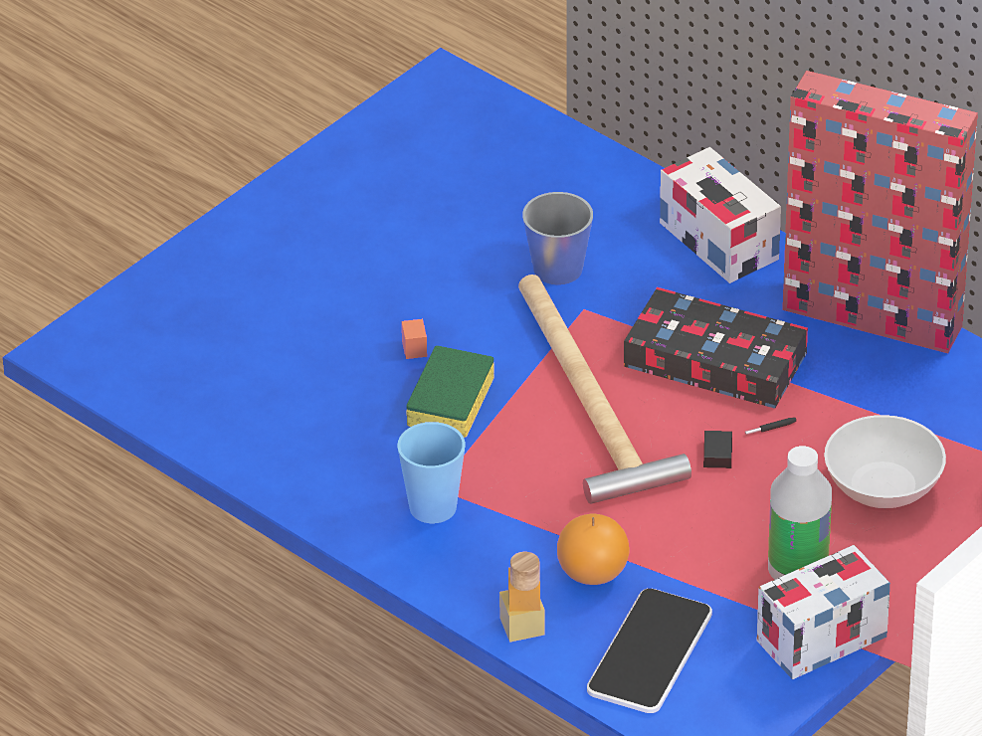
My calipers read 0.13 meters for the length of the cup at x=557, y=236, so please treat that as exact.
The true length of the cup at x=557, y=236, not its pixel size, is 0.13 meters.
